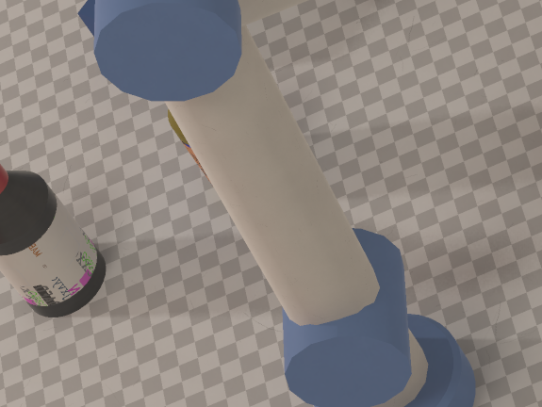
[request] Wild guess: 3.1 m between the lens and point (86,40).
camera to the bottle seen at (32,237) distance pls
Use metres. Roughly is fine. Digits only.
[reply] 1.9
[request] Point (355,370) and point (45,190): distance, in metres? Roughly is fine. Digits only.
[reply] 0.3
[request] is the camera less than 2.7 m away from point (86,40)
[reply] yes
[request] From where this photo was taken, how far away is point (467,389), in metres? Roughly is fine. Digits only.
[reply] 1.7
